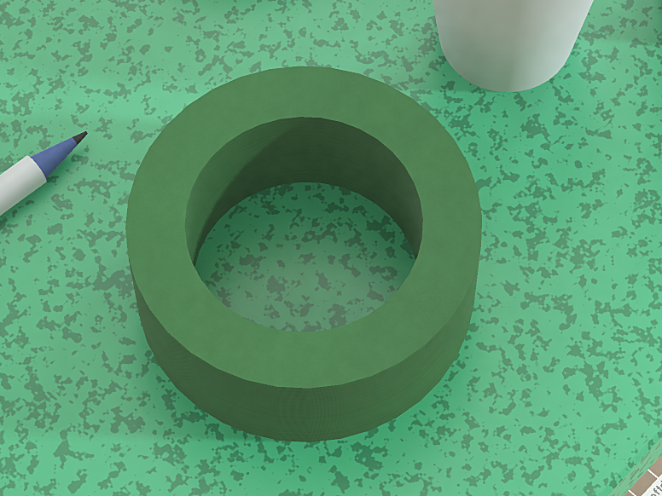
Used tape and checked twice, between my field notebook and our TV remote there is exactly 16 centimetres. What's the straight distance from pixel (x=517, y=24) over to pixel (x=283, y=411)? 14.7 centimetres
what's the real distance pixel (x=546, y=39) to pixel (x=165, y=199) 13.9 centimetres
